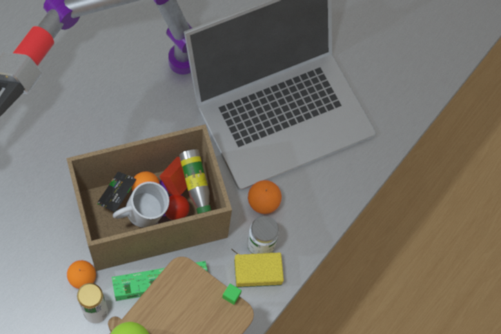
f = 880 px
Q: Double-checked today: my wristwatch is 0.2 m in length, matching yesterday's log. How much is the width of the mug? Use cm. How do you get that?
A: Distance ≈ 179.6 cm
Endpoints: (131, 222), (162, 186)
Size in pixels = √((162 - 131)² + (222 - 186)²) = 48 px
Physical size = distance × size in pixels / focal length = 179.6 × 48 / 880 = 9.8 cm
